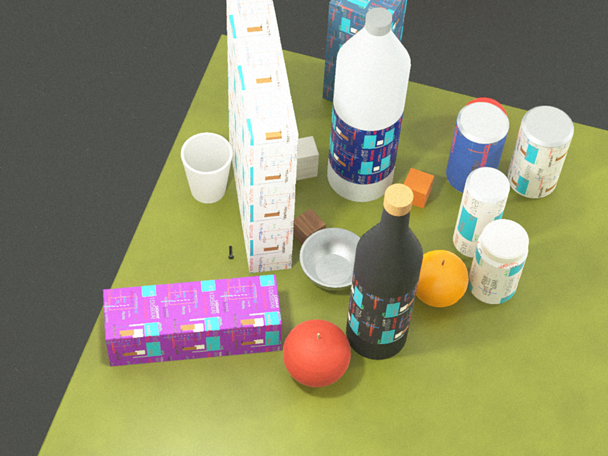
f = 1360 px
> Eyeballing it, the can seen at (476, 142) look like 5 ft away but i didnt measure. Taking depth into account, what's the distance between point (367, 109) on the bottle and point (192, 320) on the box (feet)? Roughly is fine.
Roughly 1 ft.
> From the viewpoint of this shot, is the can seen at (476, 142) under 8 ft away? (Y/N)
Y.
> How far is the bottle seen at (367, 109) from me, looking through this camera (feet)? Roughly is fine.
Roughly 5 ft.
